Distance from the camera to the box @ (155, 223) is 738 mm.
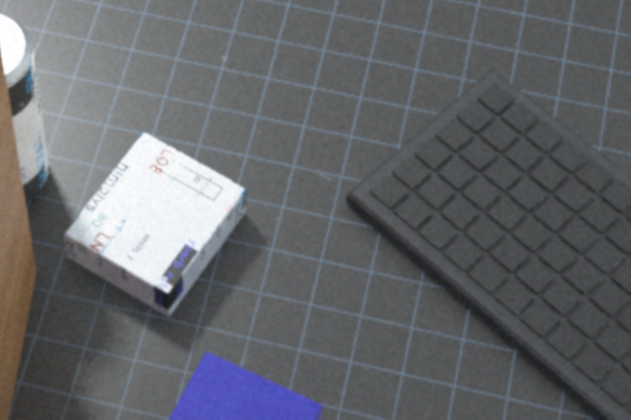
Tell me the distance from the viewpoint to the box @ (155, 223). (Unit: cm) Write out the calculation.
Distance = 73.8 cm, as given
So the depth is 73.8 cm.
